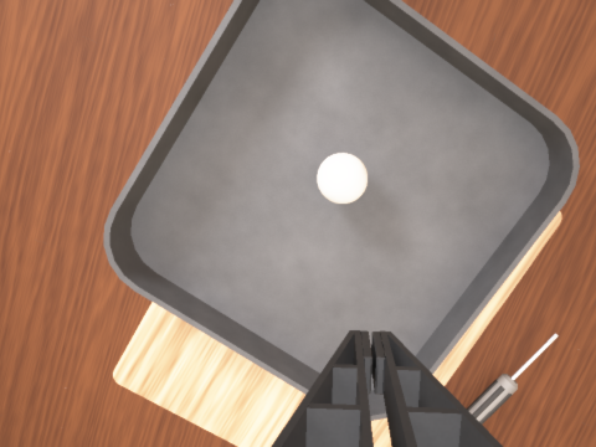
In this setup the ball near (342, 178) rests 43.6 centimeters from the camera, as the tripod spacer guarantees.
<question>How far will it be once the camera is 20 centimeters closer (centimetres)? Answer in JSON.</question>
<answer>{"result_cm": 23.6}</answer>
